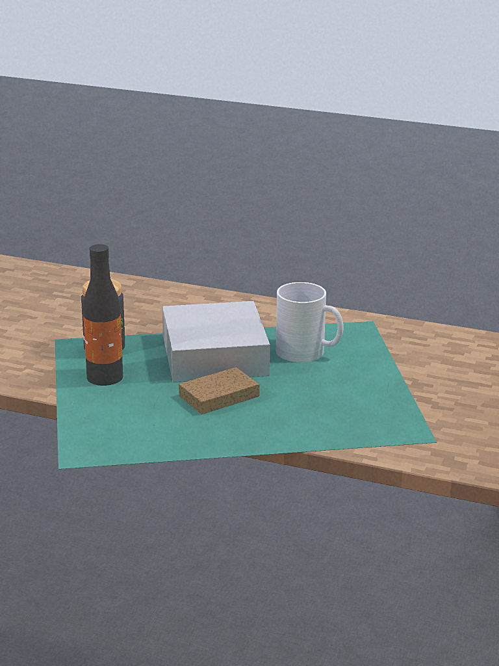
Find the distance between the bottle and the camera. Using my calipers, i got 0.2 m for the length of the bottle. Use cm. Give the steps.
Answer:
Actual size = 20.0 cm, as given
Endpoints: (98, 244), (105, 385)
Size in the image = √((105 - 98)² + (385 - 244)²) = 141 px
Focal length ≈ 1310 px
Distance = focal length · actual size / size in the image = 1310 · 20.0 / 141 = 185.8 cm
